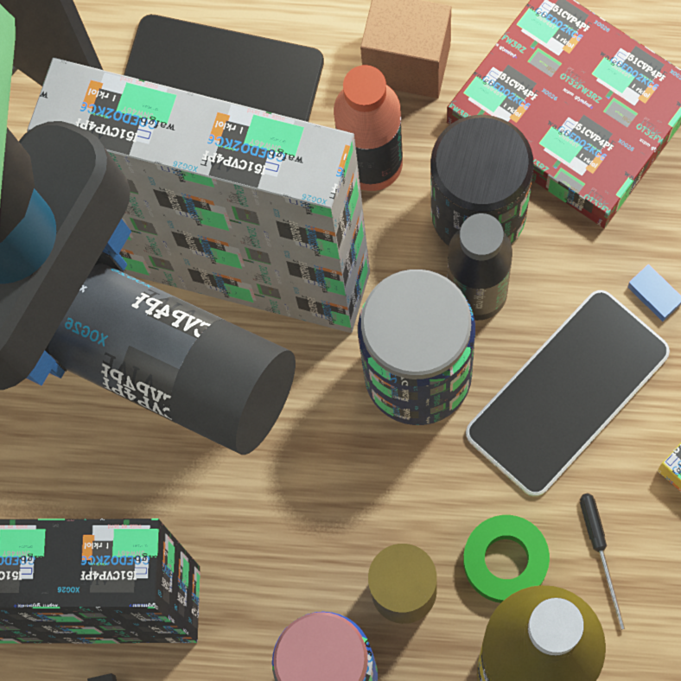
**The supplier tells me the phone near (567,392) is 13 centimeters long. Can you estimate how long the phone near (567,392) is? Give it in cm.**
13

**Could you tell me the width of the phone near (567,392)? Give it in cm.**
6.2

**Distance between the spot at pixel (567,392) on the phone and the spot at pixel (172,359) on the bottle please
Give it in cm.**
39.8

